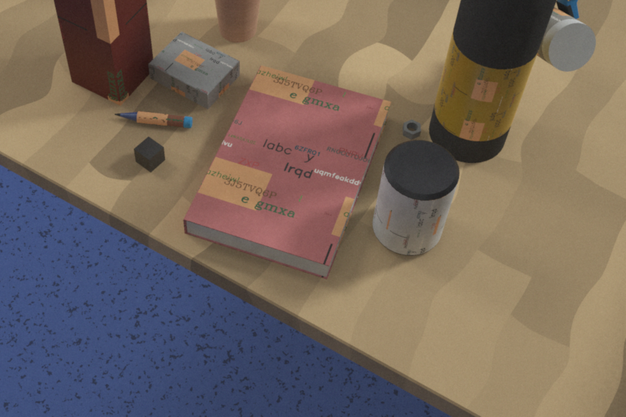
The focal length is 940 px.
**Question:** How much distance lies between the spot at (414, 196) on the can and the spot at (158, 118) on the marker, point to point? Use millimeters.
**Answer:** 330

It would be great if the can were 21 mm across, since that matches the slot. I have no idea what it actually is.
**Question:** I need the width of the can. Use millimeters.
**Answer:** 71

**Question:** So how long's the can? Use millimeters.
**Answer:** 125

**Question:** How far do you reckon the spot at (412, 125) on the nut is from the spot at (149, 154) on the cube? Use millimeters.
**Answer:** 304

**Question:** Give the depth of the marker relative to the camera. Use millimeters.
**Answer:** 1081

